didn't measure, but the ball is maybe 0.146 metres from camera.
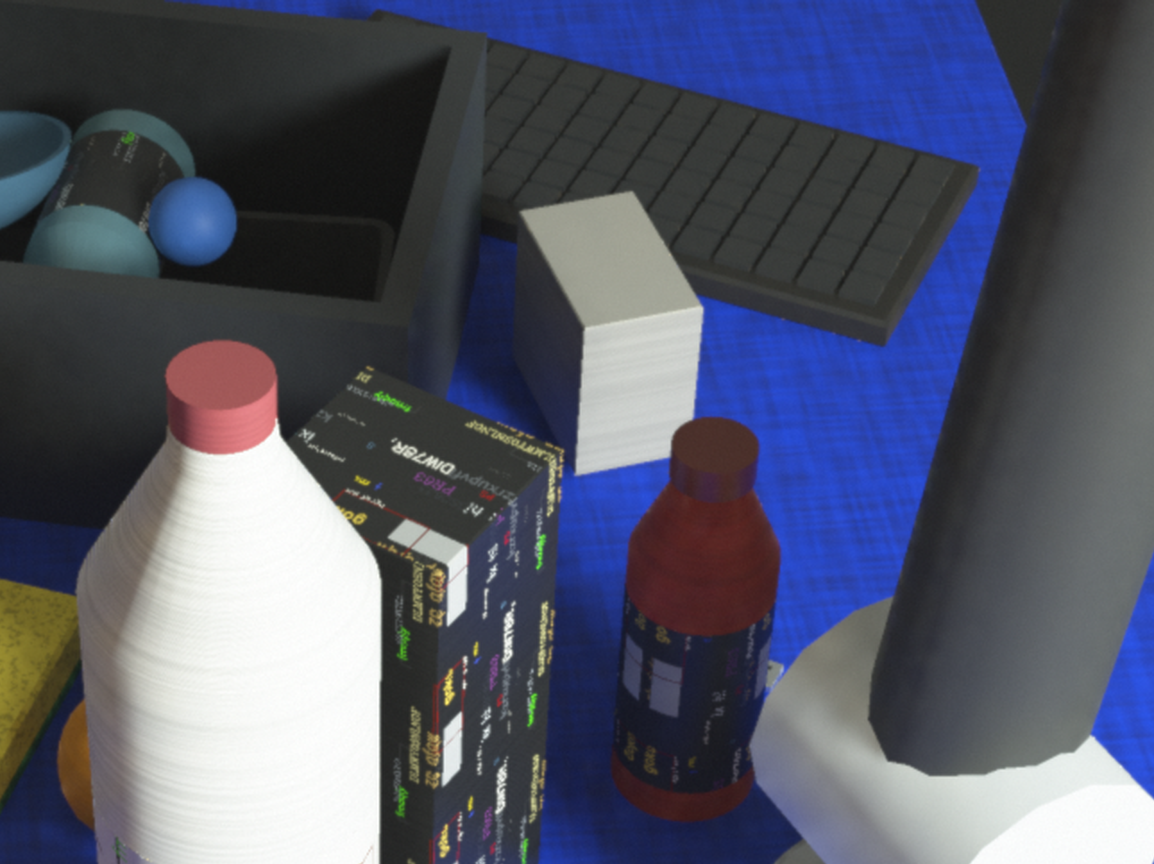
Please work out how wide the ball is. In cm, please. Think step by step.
Distance from the camera ≈ 128.8 cm
Opposite edges: (149, 221), (235, 221)
Size in the image = 235 - 149 = 86 px
Focal length ≈ 3250 px
Physical size = distance from the camera × size in the image / focal length = 128.8 × 86 / 3250 = 3.4 cm
